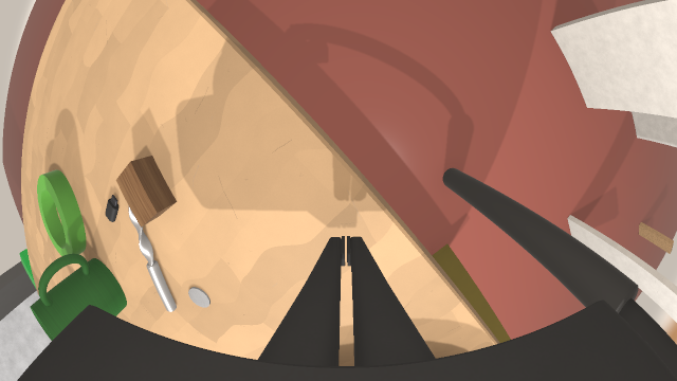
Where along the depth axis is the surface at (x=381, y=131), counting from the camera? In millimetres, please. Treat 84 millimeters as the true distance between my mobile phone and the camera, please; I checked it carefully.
Approximately 945 millimeters.
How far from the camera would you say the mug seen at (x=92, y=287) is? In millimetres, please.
Maybe 143 millimeters.
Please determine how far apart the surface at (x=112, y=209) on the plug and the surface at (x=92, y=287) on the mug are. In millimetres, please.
107 millimeters or so.
